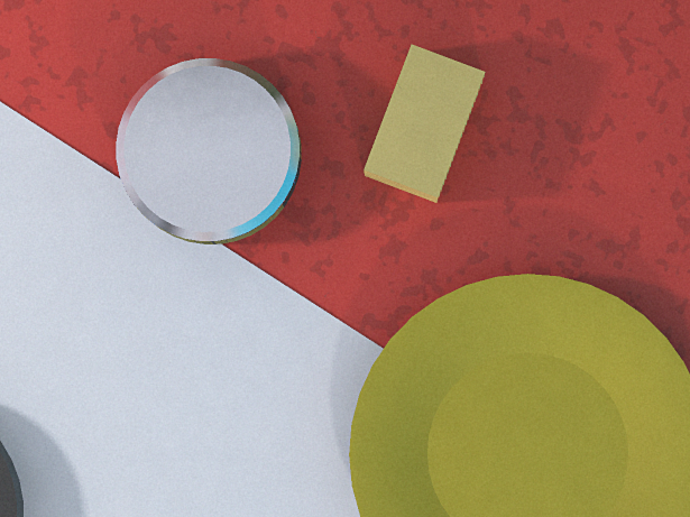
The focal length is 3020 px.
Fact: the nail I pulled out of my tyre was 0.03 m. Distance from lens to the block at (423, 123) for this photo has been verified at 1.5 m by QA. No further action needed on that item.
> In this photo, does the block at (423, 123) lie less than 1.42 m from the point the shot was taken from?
no
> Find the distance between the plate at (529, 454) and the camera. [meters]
1.52
